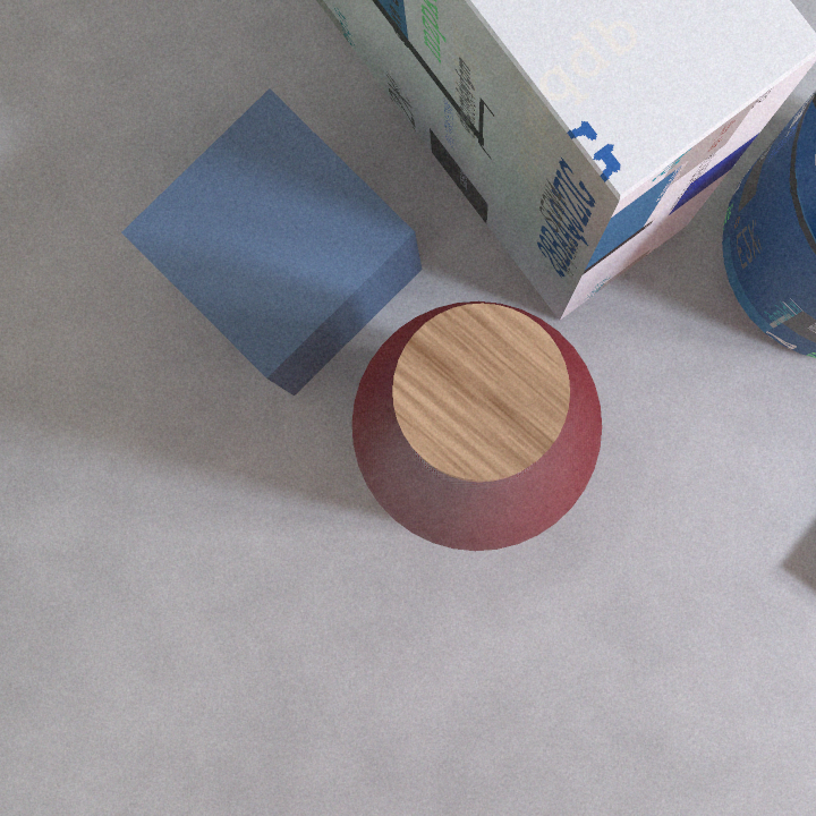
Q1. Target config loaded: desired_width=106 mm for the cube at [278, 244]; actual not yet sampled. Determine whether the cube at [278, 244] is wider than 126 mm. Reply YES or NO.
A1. NO

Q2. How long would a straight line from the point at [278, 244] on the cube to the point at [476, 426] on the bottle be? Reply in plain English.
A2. The distance is about 190 mm.

